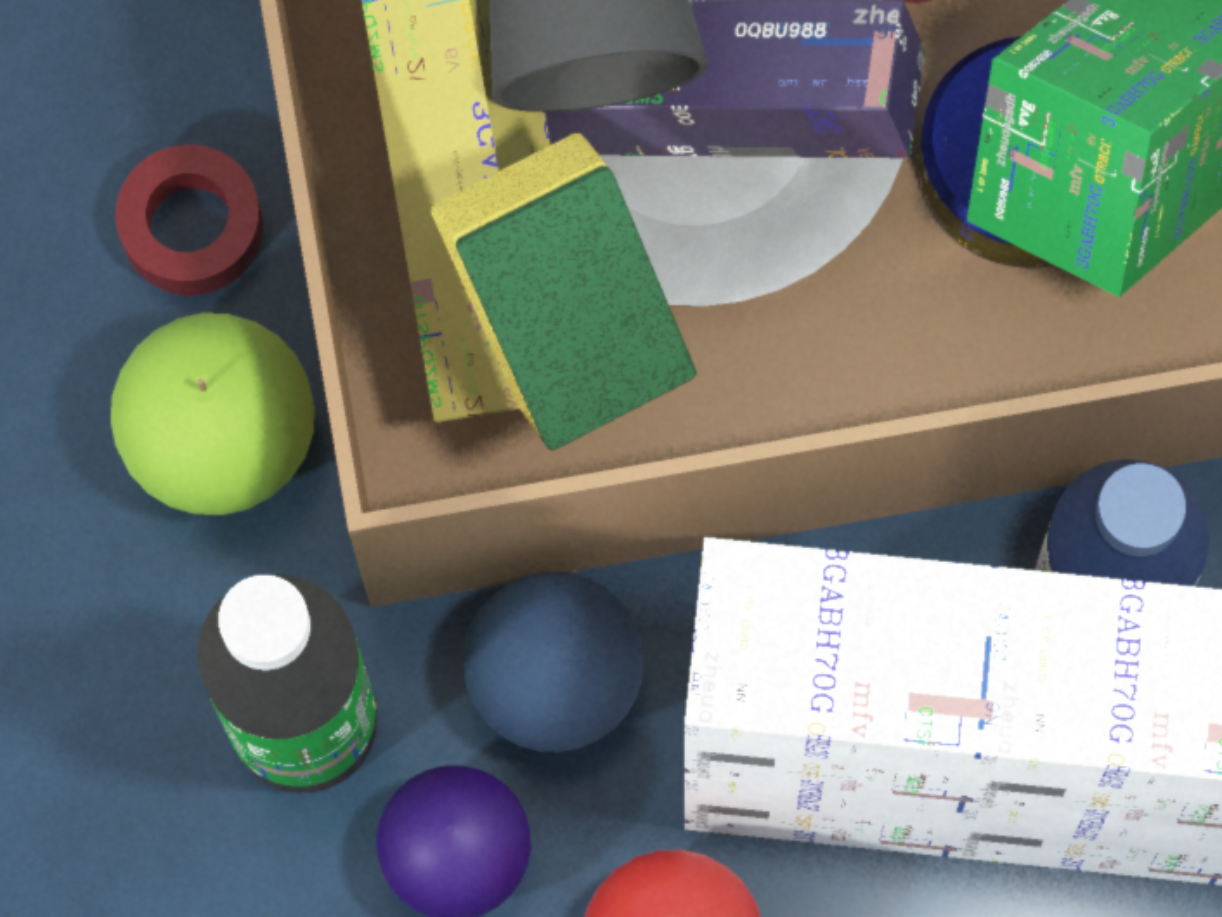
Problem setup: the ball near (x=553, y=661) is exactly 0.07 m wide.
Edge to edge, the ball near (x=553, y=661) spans 0.07 m.
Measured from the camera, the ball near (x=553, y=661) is 1.75 m away.
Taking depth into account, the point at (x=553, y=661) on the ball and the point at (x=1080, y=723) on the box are 0.24 m apart.
